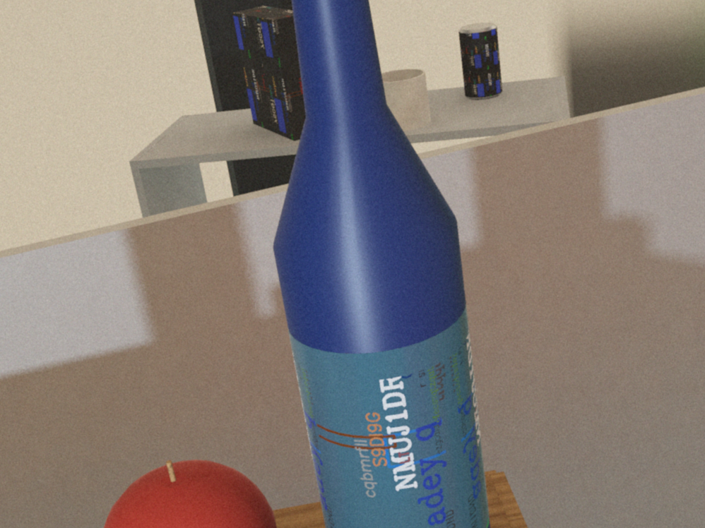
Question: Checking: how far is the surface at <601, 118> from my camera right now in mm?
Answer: The surface at <601, 118> has a depth from the camera of 1012 mm.

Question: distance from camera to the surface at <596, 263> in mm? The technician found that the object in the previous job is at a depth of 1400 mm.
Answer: The camera sees the surface at <596, 263> at a depth of 1068 mm.

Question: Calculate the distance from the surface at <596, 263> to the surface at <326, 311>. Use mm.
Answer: Going straight from the surface at <596, 263> to the surface at <326, 311> covers 731 mm.

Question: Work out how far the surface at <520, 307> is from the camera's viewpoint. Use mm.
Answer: Relative to the camera, the surface at <520, 307> sits at a depth of 1058 mm.

